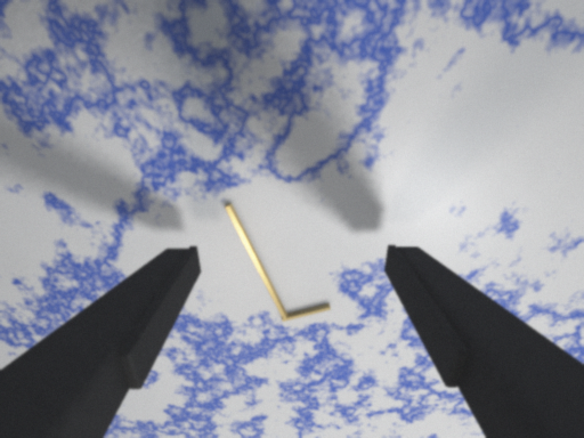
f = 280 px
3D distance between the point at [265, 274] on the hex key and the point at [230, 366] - 6.4 cm.
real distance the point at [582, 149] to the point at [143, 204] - 14.7 cm.
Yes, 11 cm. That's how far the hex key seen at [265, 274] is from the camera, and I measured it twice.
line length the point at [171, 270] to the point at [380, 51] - 8.2 cm.
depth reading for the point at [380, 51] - 7.7 cm.
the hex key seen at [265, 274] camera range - 11 cm.
